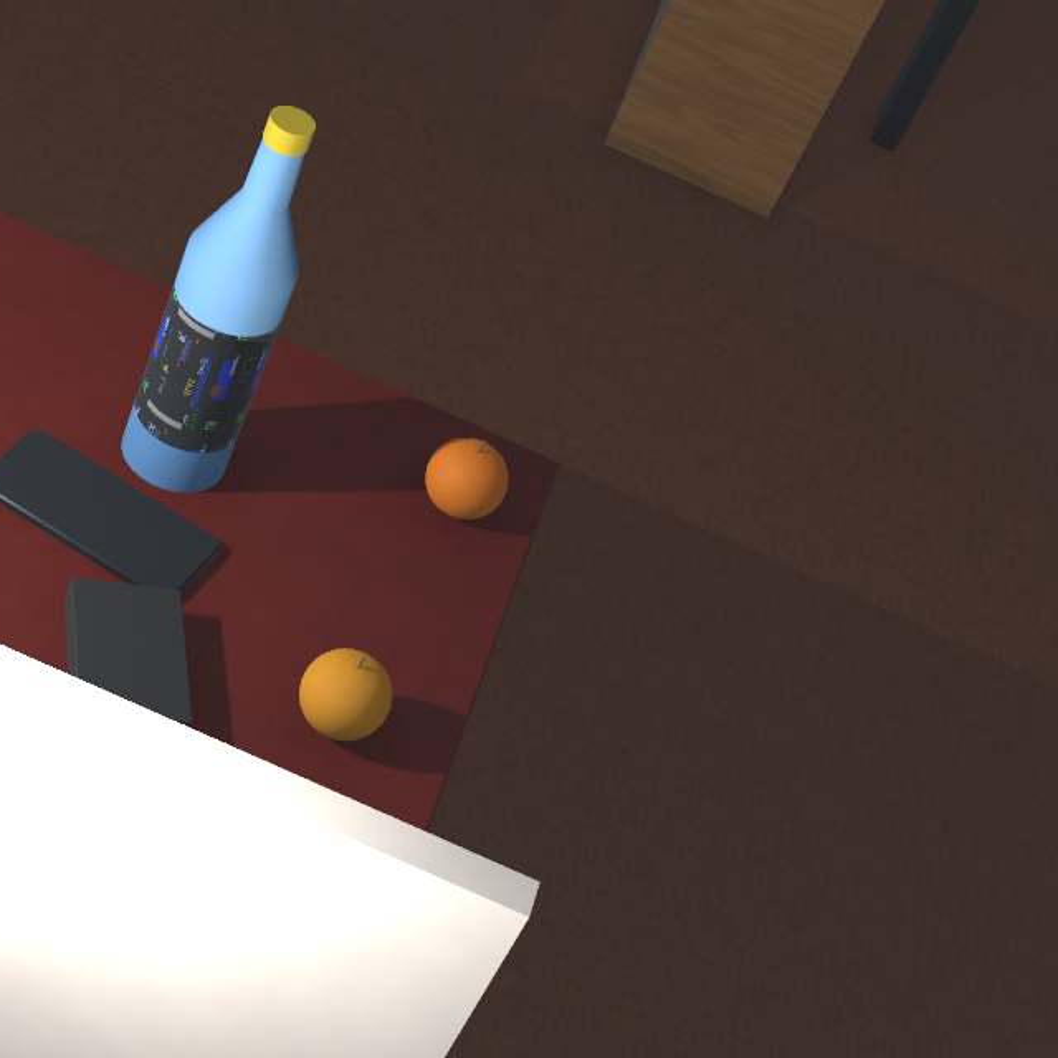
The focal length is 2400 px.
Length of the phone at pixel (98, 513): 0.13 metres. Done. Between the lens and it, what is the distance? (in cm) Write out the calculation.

True size = 13.0 cm (as stated)
Edge pixels: (3, 455), (195, 575)
Size in pixels = √((195 − 3)² + (575 − 455)²) = 226 px
Distance from the camera = focal length × true size ÷ size in pixels = 2400 × 13.0 ÷ 226 = 138.1 cm
